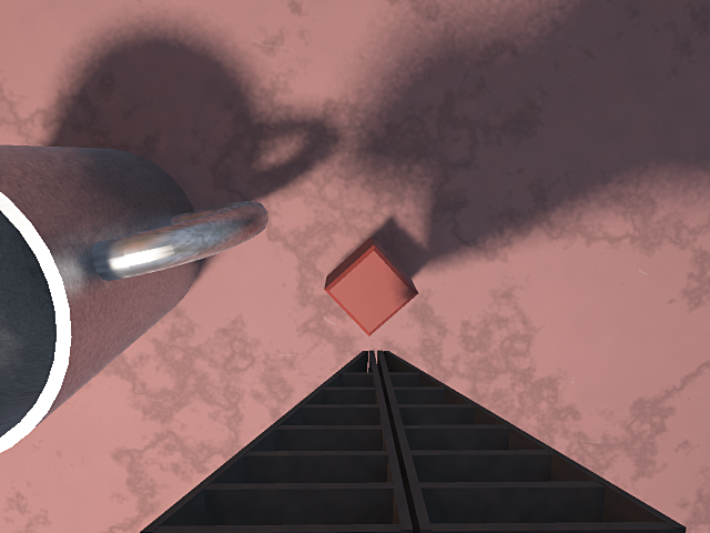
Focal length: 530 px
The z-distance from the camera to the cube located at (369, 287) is 19 cm.
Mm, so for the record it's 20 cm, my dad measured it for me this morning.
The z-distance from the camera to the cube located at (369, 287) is 20 cm.
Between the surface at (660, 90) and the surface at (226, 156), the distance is 18 cm.
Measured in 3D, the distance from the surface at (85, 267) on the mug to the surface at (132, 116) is 11 cm.
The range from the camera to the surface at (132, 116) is 21 cm.
